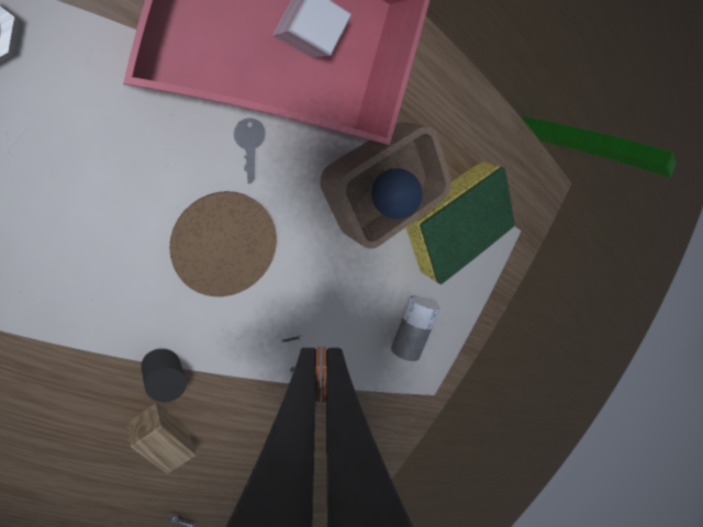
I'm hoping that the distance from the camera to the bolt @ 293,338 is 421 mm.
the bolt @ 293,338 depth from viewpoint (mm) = 383
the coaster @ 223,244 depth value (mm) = 314
